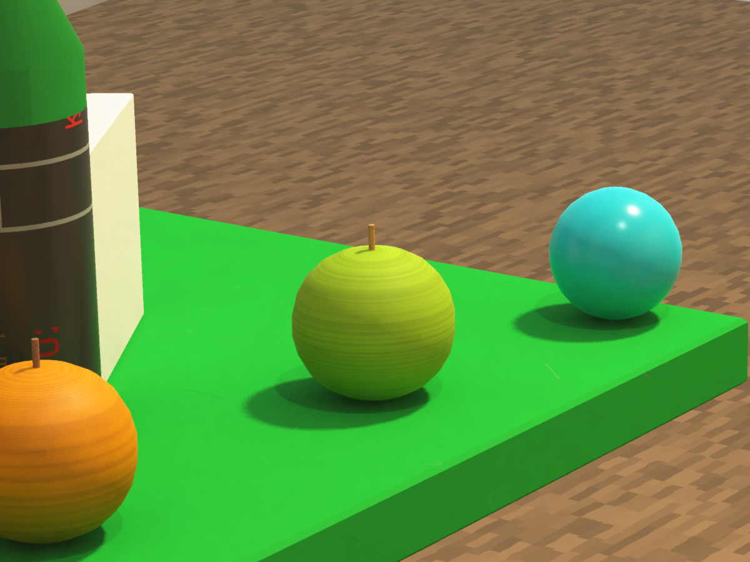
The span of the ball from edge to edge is 5.6 cm.
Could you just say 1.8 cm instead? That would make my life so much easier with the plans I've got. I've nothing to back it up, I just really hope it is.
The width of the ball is 5.6 cm.
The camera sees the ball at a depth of 119.6 cm.
